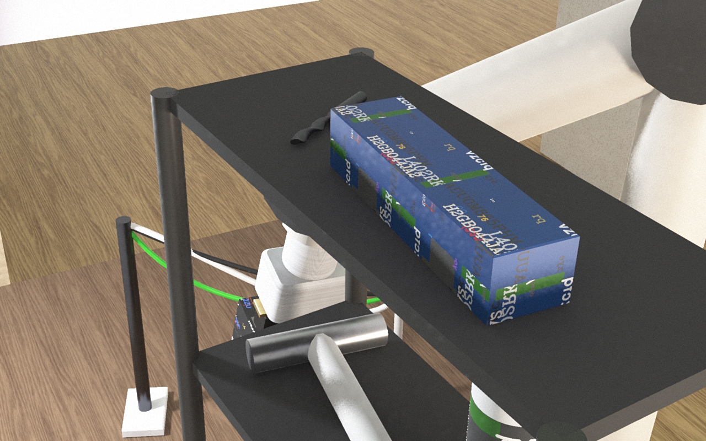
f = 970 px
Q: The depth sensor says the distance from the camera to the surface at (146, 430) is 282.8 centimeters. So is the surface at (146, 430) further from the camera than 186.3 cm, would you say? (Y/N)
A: Y
